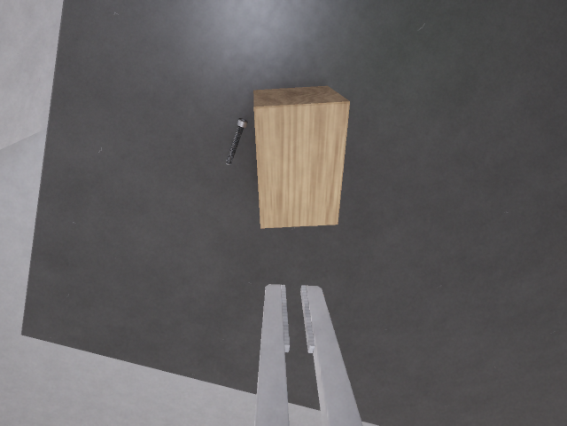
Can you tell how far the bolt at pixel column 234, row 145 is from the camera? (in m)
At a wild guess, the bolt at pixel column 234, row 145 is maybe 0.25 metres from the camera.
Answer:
0.276
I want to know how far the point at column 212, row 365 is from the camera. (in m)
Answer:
0.449
